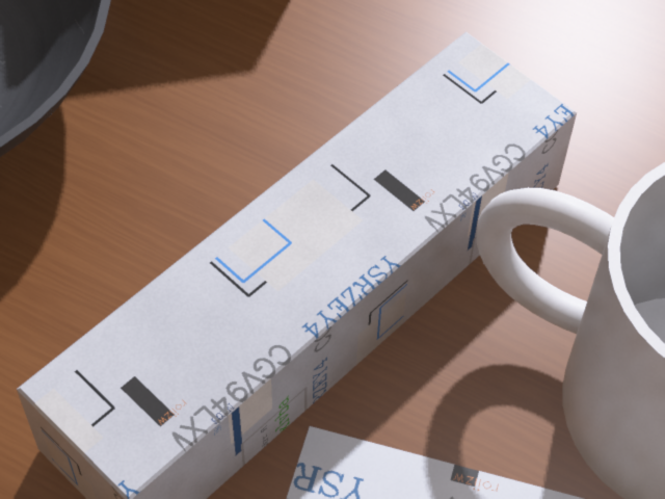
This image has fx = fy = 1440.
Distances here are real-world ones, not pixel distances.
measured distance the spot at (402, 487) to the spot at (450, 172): 9cm.
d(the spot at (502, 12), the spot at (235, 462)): 20cm.
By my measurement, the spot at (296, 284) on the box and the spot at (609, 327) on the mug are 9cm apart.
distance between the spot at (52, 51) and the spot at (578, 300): 20cm.
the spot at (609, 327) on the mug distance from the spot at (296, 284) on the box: 9cm.
